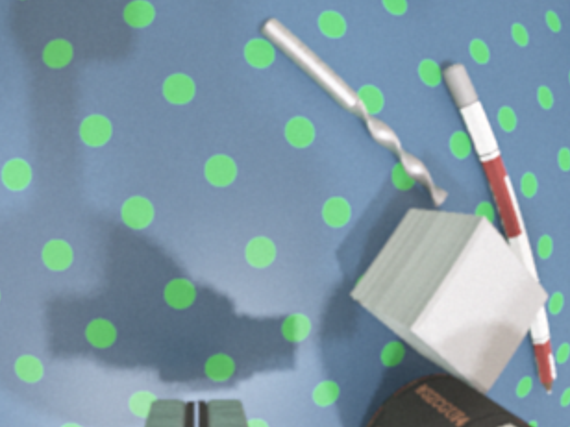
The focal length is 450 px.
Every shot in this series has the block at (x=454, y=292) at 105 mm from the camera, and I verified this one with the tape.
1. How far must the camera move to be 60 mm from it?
It works out to 45 mm.
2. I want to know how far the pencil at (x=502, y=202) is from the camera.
Depth: 149 mm.
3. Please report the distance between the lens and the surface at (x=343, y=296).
140 mm.
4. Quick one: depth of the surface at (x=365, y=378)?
The camera is 144 mm from the surface at (x=365, y=378).
